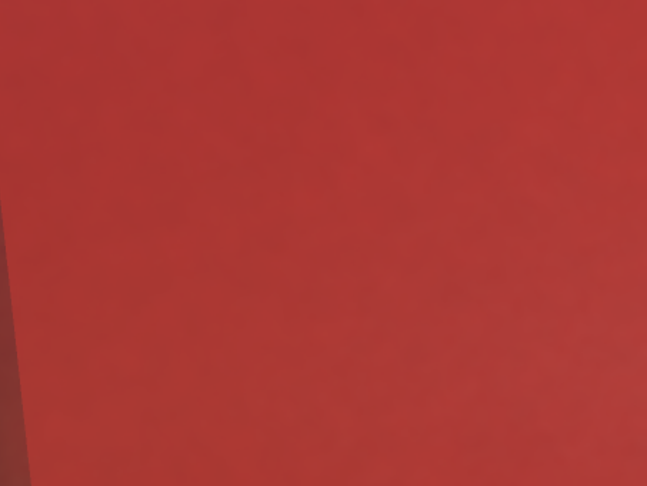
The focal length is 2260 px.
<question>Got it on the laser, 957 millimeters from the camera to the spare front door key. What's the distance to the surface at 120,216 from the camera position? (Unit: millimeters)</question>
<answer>333 millimeters.</answer>
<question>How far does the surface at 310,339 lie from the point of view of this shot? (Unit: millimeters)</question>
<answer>350 millimeters.</answer>
